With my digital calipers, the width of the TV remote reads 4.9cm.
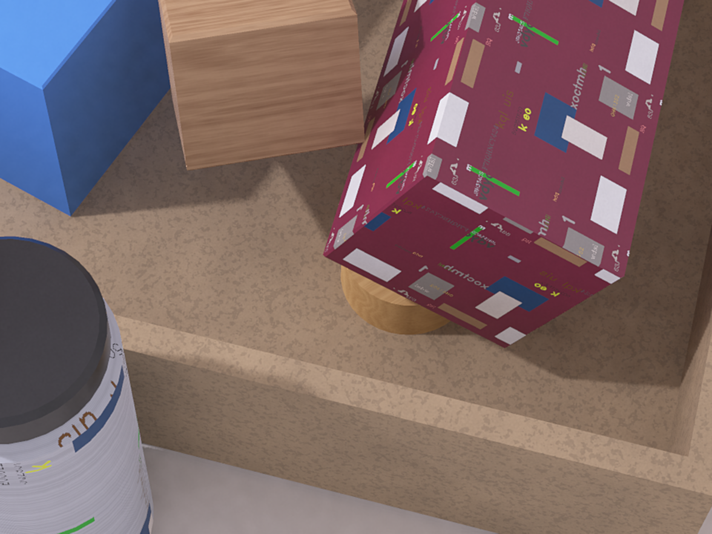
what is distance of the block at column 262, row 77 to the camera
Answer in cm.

61.6 centimeters.

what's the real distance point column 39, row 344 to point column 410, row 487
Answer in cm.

16.8 centimeters.

